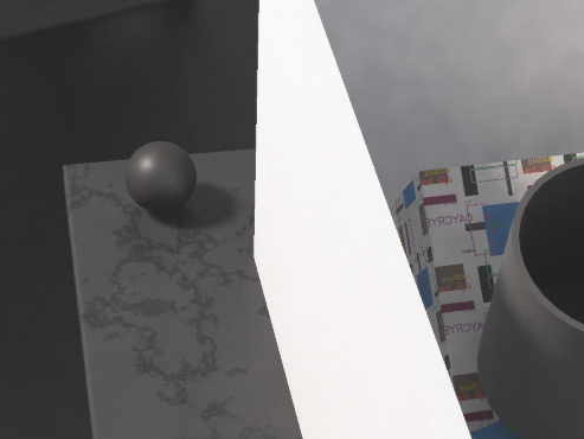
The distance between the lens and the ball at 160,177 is 93 centimeters.
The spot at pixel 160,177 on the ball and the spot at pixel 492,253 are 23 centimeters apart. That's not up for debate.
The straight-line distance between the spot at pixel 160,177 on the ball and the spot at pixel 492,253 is 23 centimeters.
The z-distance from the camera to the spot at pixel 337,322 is 72 centimeters.
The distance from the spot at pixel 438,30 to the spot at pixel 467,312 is 16 centimeters.
